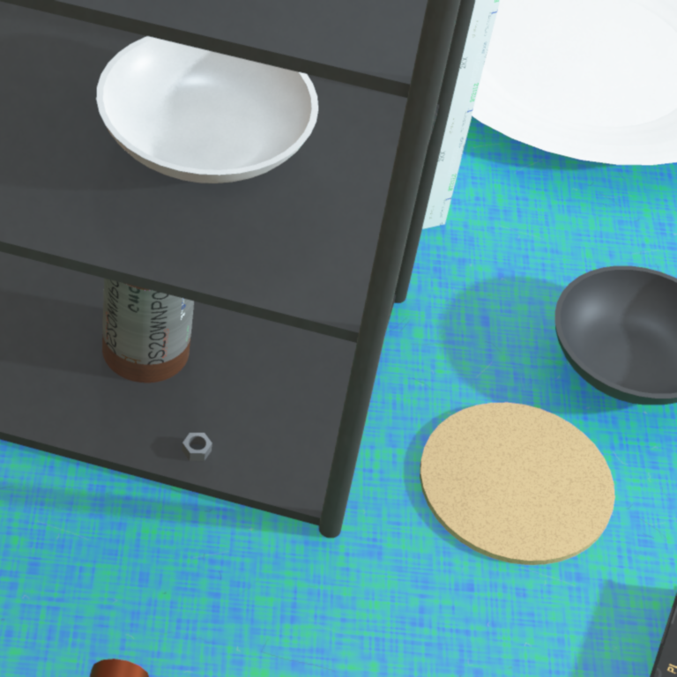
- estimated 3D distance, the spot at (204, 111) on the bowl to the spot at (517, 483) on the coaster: 246 mm
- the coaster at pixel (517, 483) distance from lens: 844 mm
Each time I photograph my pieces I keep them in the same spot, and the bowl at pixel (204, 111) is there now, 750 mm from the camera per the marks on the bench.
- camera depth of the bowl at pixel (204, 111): 750 mm
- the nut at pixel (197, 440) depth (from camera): 793 mm
